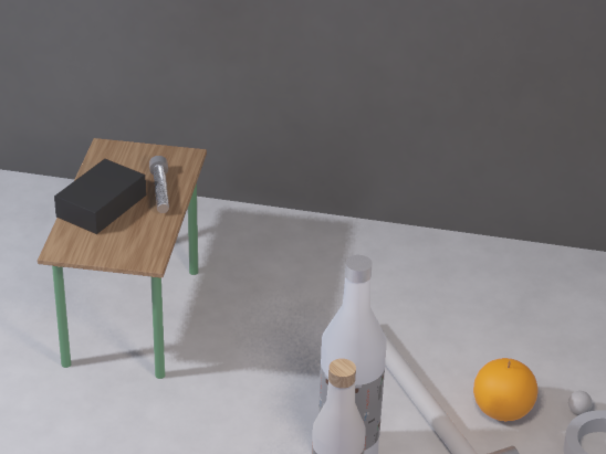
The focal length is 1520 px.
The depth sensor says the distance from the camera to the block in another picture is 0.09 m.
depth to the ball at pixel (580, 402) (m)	1.94
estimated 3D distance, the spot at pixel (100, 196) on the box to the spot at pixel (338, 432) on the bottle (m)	0.46
